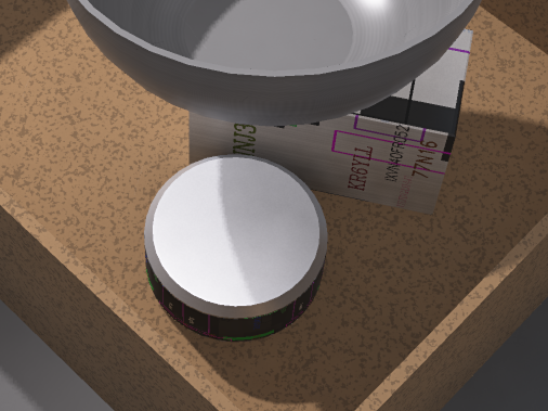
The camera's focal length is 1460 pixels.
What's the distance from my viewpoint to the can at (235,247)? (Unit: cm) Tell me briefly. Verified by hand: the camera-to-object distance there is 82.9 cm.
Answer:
The can at (235,247) sits 82.9 cm from the camera.
